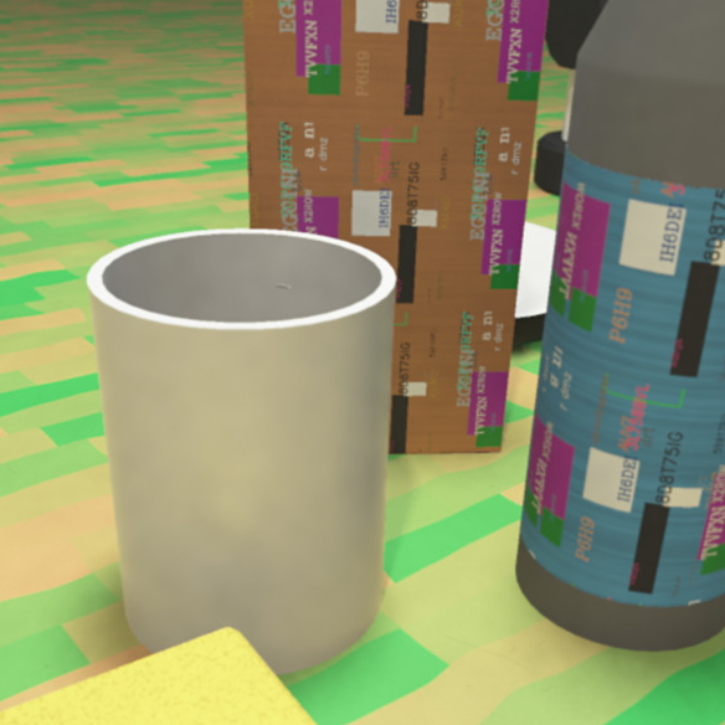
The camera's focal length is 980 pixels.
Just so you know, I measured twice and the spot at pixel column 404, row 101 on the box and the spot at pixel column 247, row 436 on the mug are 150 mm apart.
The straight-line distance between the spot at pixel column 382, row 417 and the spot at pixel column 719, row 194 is 104 mm.
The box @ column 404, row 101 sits 338 mm from the camera.
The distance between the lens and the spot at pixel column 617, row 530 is 272 mm.
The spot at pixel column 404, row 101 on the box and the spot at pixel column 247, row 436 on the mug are 150 mm apart.
